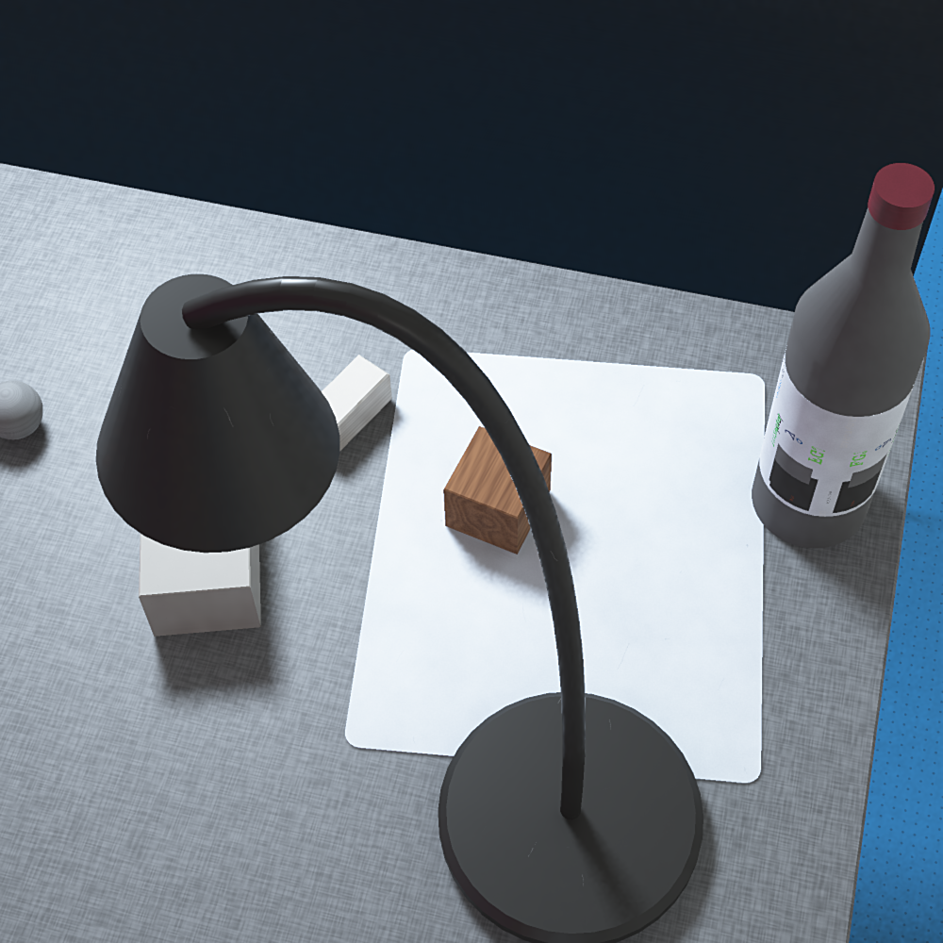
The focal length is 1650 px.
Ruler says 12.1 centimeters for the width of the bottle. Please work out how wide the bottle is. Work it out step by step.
Actual span = 12.1 cm (as stated)
Answer: 12.1 cm
